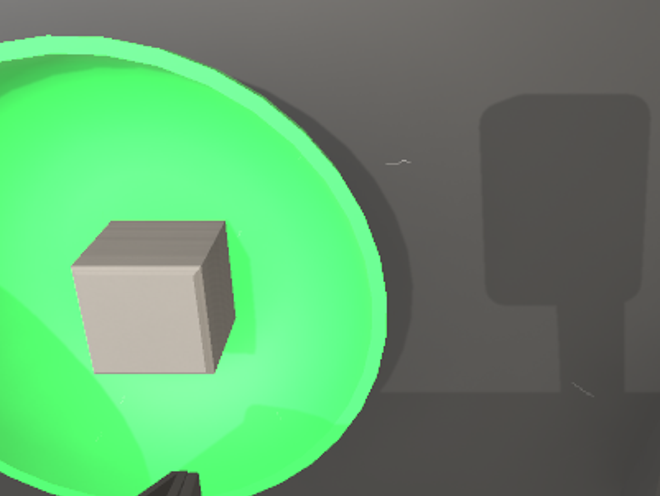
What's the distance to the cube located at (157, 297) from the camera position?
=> 14.7 cm
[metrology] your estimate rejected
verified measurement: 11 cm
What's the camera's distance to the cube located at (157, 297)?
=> 11 cm
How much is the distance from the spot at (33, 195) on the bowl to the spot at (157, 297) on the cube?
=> 3.3 cm
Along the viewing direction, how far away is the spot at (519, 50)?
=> 11.2 cm
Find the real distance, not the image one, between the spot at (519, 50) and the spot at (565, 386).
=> 6.8 cm
